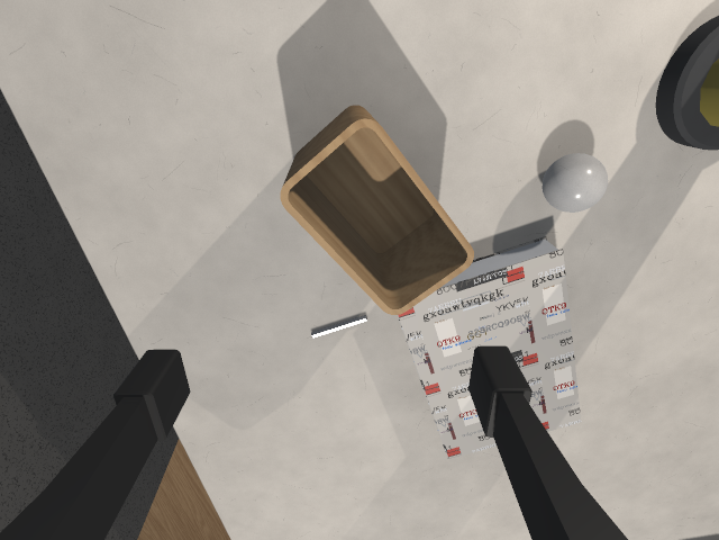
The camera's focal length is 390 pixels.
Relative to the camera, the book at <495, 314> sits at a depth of 33.4 cm.
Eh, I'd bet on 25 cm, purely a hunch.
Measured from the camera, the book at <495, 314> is 33.4 cm away.
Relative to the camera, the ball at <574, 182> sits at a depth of 27.4 cm.
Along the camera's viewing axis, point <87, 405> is 66.6 cm out.
